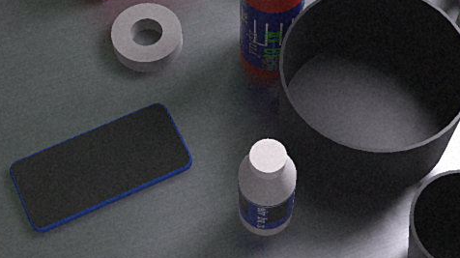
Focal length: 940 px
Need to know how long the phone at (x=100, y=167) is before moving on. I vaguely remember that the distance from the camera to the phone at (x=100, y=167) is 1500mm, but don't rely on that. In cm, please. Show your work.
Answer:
Depth ≈ 86.8 cm
Endpoints: (20, 200), (179, 132)
Apparent size = sqrt((179 - 20)^2 + (200 - 132)^2) = 173 px
Real size = depth * apparent size / focal length = 86.8 * 173 / 940 = 16.0 cm
